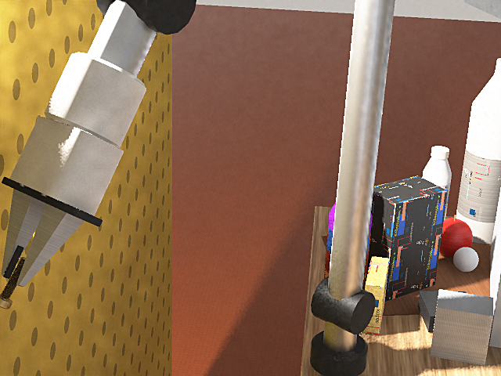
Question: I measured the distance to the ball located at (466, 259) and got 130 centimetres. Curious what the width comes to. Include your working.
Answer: Distance = 130.0 cm, as given
Edges: (453, 259), (477, 259)
Size in the image = 477 - 453 = 24 px
Focal length ≈ 890 px
True size = distance * size in the image / focal length = 130.0 * 24 / 890 = 3.5 cm
